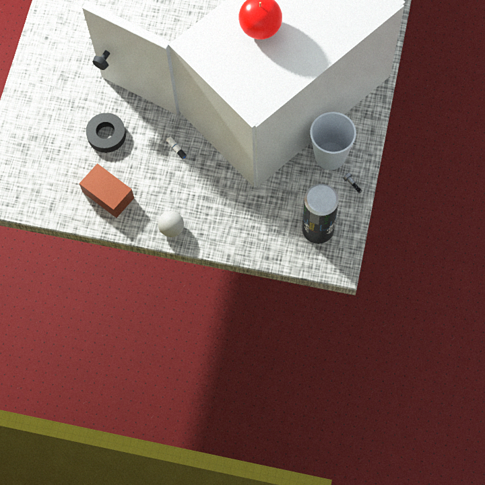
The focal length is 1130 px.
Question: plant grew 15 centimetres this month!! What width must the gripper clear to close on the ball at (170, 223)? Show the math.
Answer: Distance ~ 184.0 cm
Endpoints: (157, 223), (183, 223)
Size in pixels = 183 - 157 = 26 px
True size = distance * size in pixels / focal length = 184.0 * 26 / 1130 = 4.2 cm
